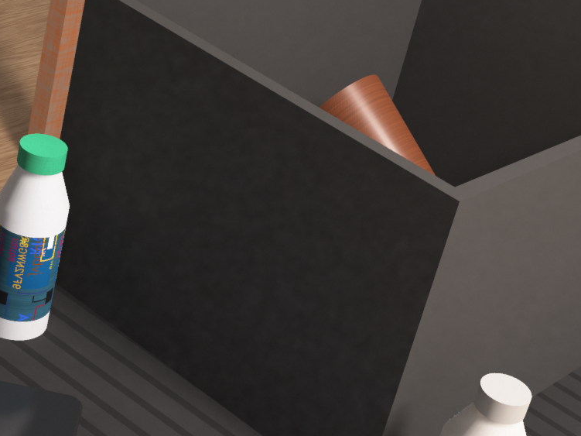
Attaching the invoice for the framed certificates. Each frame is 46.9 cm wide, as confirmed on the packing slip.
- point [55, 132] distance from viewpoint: 272.8 cm
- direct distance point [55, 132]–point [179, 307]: 176.1 cm
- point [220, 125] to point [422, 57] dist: 40.8 cm
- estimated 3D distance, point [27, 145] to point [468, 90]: 45.8 cm
